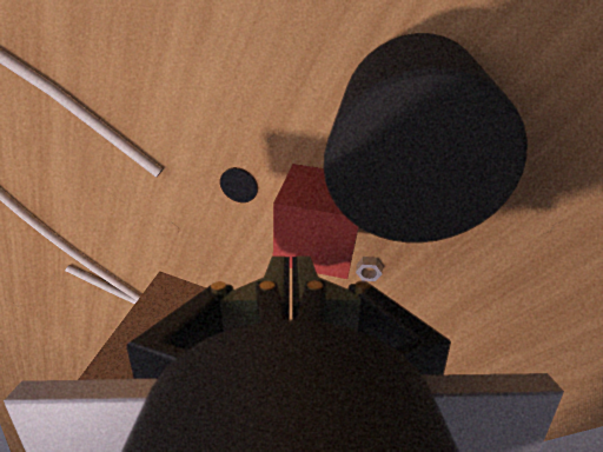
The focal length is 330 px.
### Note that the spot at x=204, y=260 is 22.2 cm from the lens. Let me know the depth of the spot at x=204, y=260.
Seen from the camera, the spot at x=204, y=260 lies at a depth of 22.2 cm.

